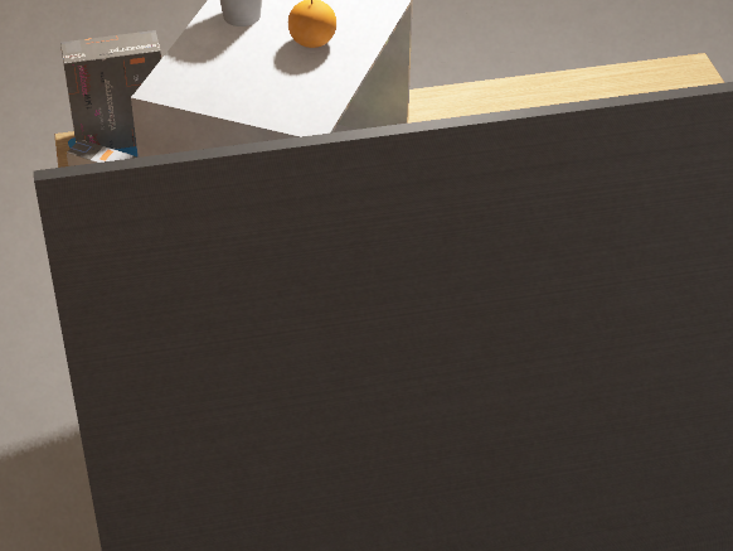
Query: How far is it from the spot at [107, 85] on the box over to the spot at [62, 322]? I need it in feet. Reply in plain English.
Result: Looks like 2.3ft.
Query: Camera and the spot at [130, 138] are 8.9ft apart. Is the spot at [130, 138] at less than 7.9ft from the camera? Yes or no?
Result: no
